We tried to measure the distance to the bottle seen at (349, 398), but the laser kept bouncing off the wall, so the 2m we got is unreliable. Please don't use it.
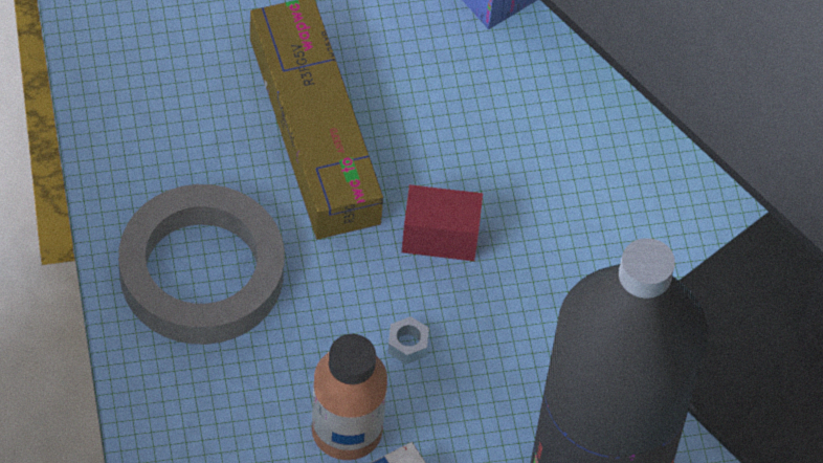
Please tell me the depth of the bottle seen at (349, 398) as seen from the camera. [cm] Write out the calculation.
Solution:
Real span ≈ 4.6 cm
Opposite edges: (313, 394), (384, 400)
Apparent span = √((384 - 313)² + (400 - 394)²) = 71 px
Focal length ≈ 3130 px
Distance from the camera = focal length × real span / apparent span = 3130 × 4.6 / 71 = 202.8 cm
